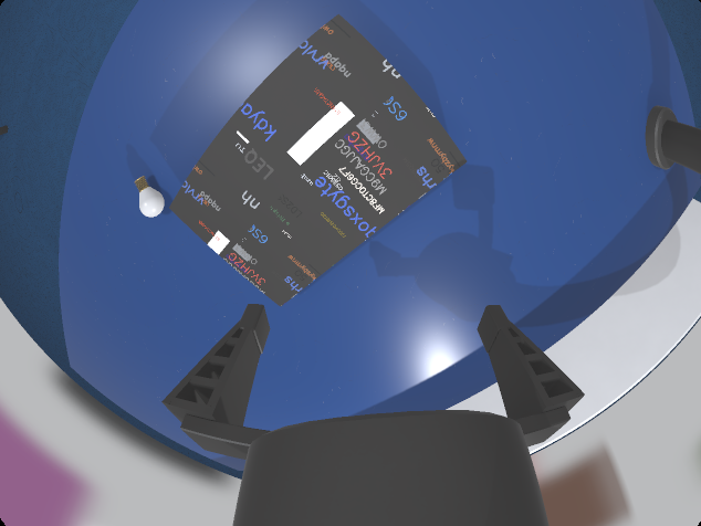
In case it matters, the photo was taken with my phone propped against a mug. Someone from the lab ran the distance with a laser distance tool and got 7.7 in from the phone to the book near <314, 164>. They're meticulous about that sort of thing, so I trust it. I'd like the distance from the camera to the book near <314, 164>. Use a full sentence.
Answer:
The scene depth at the book near <314, 164> is 7.7 in.
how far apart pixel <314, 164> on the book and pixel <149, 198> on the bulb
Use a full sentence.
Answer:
The Euclidean distance from pixel <314, 164> on the book to pixel <149, 198> on the bulb measures 7.1 in.
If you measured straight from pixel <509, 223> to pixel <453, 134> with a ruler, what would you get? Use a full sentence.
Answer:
Between pixel <509, 223> and pixel <453, 134>, the distance is 4.5 in.
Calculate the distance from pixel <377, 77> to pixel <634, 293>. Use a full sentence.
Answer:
The 3D distance between pixel <377, 77> and pixel <634, 293> comes to 21.9 in.
